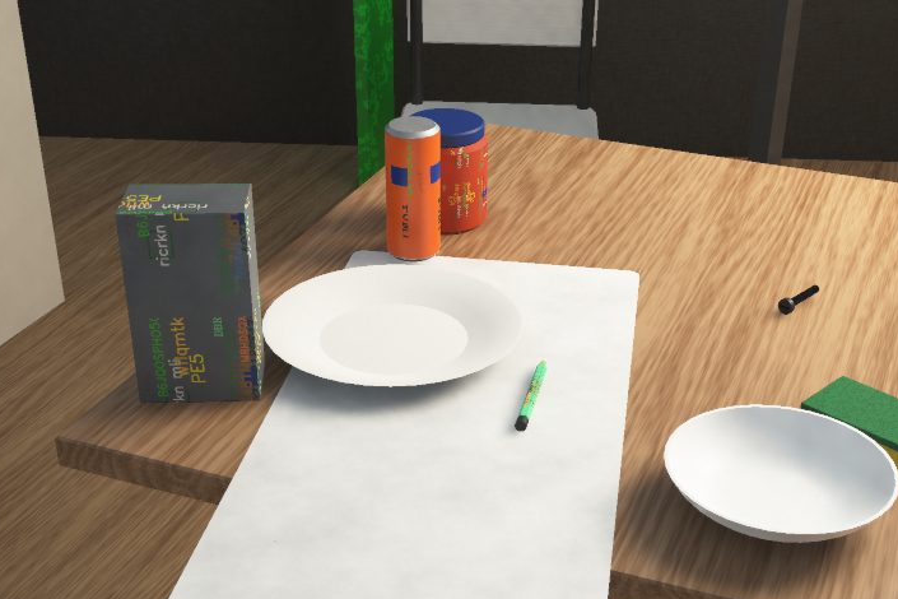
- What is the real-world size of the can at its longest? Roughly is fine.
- 0.14 meters or so.
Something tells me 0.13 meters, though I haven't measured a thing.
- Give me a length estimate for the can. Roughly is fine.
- About 0.14 meters, I think.
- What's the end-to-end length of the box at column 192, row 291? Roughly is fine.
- I'd say 0.18 meters.
